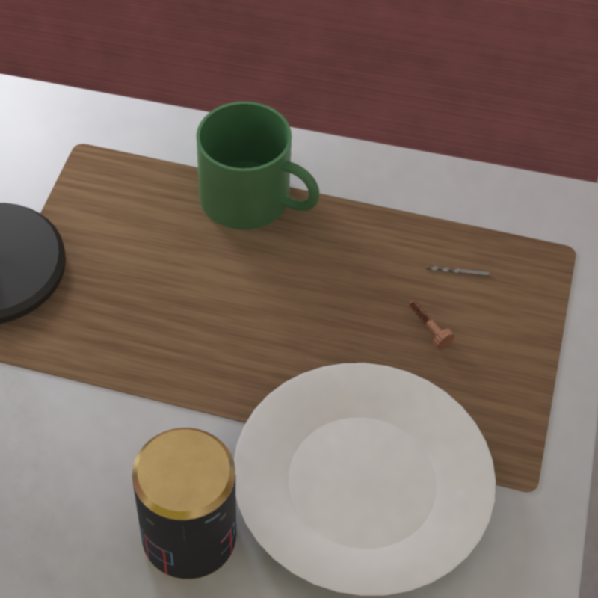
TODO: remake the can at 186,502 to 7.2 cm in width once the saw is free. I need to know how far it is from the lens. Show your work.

Actual size ≈ 7.1 cm
Edges: (136, 503), (235, 503)
Size in the image = 235 - 136 = 99 px
Focal length ≈ 1240 px
Depth = focal length * actual size / size in the image = 1240 * 7.1 / 99 = 88.9 cm
